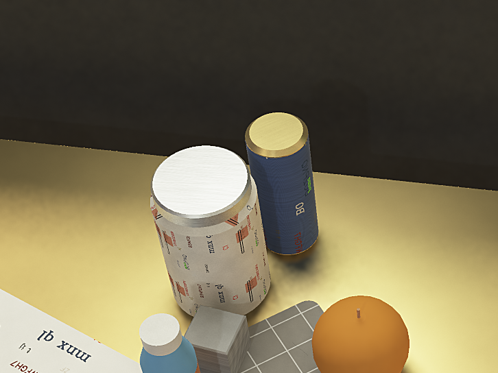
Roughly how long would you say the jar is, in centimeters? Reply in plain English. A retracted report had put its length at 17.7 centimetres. 14 centimetres or so.
